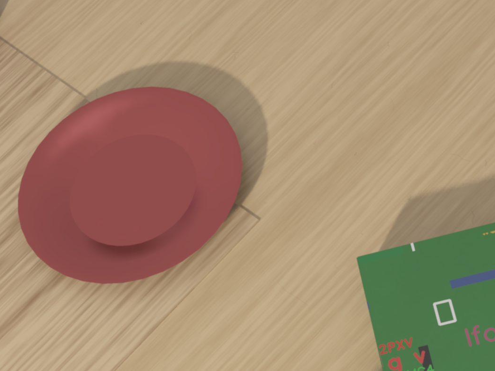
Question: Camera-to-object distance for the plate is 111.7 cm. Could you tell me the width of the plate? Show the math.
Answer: Depth ≈ 111.7 cm (your figure)
Edge pixels: (26, 240), (232, 130)
Size in pixels = √((232 − 26)² + (240 − 130)²) = 234 px
Focal length ≈ 1340 px
Real size = depth × size in pixels / focal length = 111.7 × 234 / 1340 = 19.5 cm
